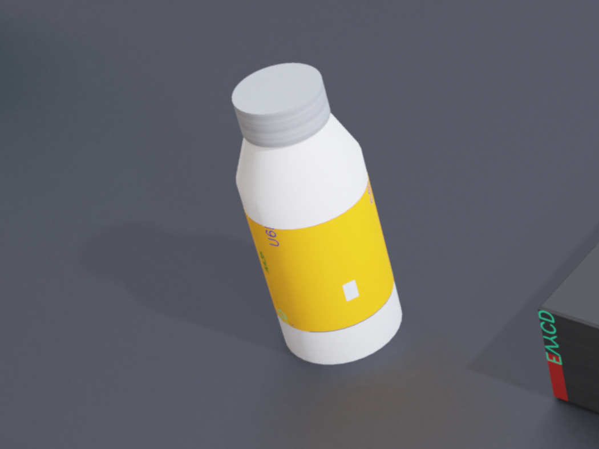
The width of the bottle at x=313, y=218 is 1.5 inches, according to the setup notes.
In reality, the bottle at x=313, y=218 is 1.5 inches wide.
